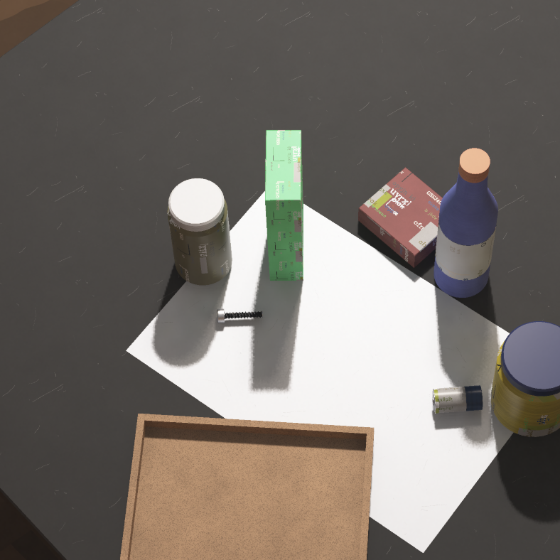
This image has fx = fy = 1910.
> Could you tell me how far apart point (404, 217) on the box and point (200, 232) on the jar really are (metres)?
0.24m
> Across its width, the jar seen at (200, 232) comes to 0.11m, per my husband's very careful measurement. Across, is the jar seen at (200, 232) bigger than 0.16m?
no
